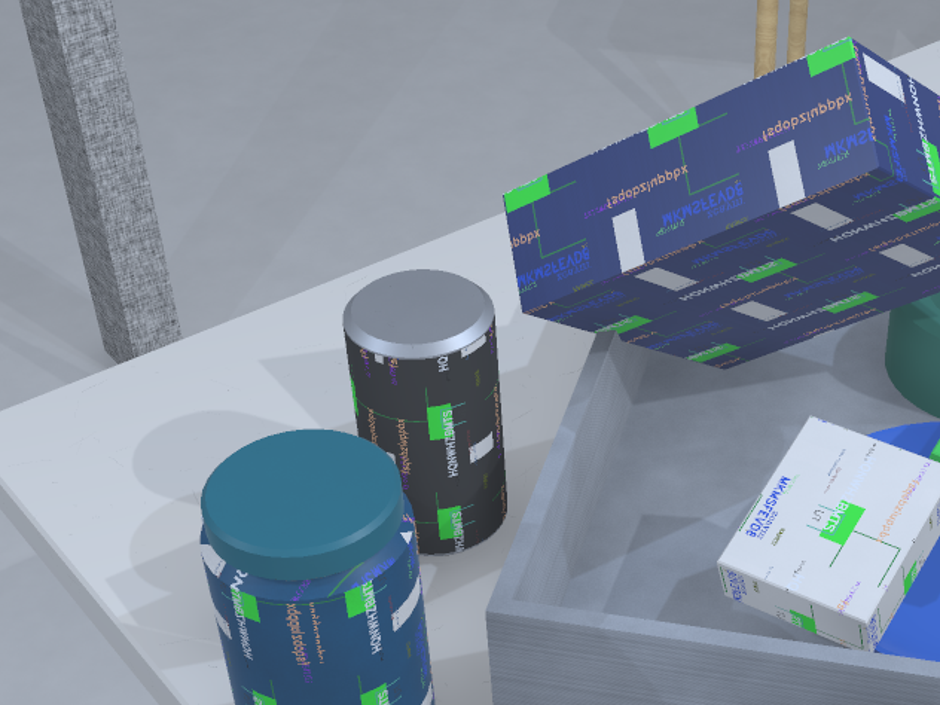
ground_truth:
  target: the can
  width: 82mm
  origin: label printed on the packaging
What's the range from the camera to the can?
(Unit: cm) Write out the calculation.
Real size ≈ 8.2 cm (from the question)
Opposite edges: (357, 422), (500, 402)
Size in pixels = √((500 − 357)² + (422 − 402)²) = 144 px
Focal length ≈ 1750 px
Distance = focal length × real size ÷ size in pixels = 1750 × 8.2 ÷ 144 = 99.7 cm
